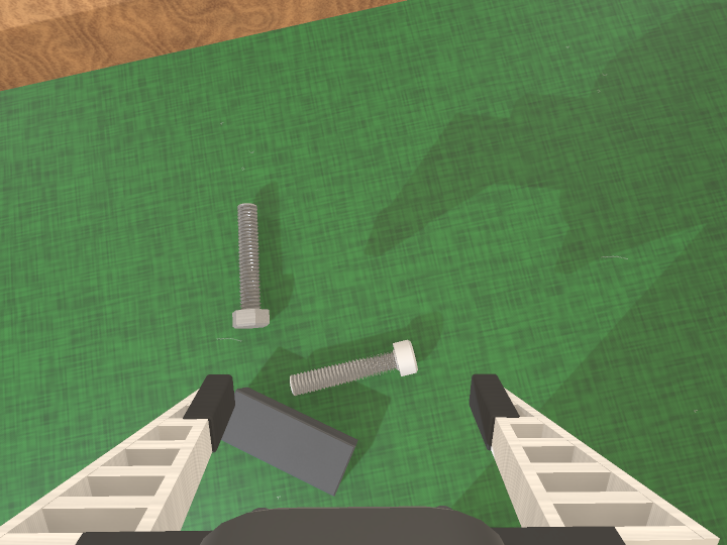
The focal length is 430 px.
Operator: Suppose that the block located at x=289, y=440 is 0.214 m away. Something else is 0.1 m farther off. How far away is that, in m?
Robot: That comes to 0.314 m.
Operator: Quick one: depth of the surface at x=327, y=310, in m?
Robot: 0.245 m.
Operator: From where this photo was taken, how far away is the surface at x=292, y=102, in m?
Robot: It's 0.272 m away.
